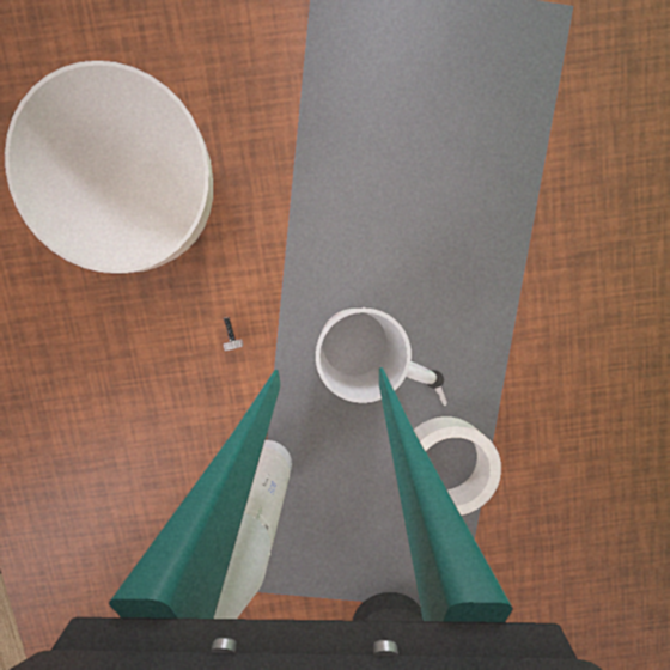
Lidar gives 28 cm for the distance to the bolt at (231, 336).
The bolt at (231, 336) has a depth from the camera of 28 cm.
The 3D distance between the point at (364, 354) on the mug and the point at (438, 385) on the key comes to 9.3 cm.
